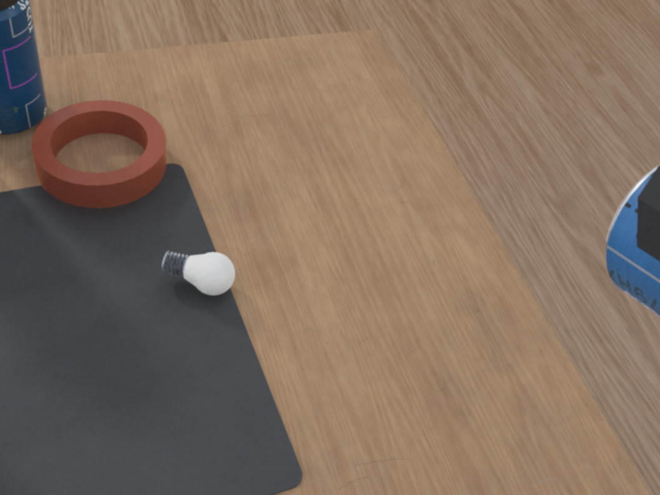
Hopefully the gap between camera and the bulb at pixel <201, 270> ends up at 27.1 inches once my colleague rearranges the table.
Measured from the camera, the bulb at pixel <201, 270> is 23.4 inches away.
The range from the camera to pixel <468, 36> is 93 inches.
